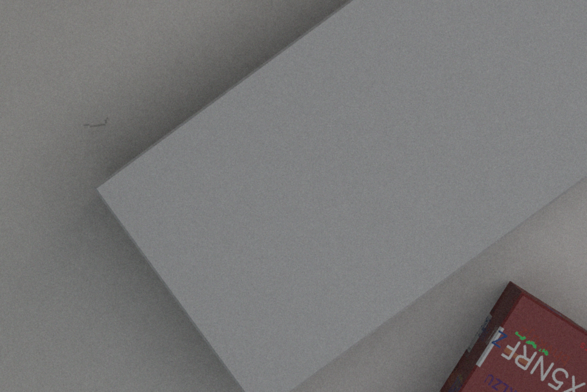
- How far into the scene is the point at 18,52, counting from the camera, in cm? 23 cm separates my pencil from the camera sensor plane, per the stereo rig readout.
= 76.4
